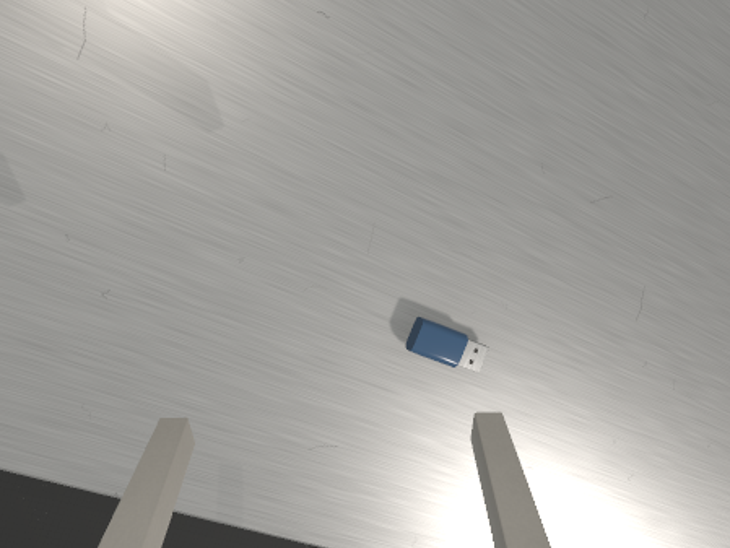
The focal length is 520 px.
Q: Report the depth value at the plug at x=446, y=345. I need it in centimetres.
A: Roughly 21.8 cm.
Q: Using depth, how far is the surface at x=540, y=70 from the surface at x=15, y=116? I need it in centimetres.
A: Somewhere around 20.2 cm.
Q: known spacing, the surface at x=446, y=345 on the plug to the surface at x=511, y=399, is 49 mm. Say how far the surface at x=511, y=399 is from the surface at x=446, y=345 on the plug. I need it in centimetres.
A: It comes to 4.9 cm.
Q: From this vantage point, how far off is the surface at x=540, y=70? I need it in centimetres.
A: 22.1 cm.
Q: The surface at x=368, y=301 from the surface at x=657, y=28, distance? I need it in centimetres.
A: I get 17.9 cm.
